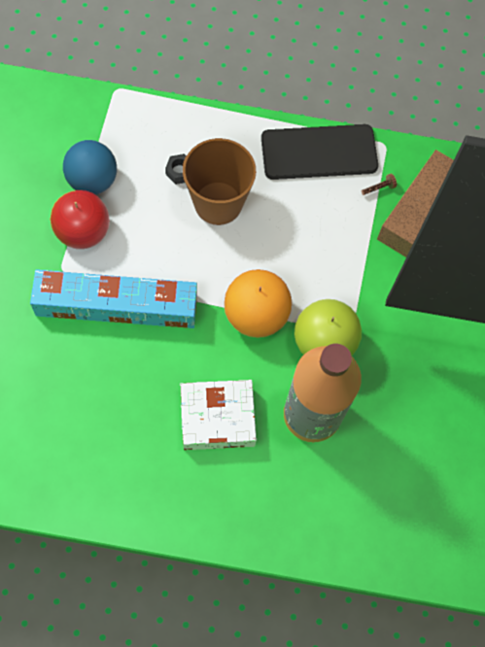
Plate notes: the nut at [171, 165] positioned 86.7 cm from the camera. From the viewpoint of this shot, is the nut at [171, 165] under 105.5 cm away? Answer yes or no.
Yes.
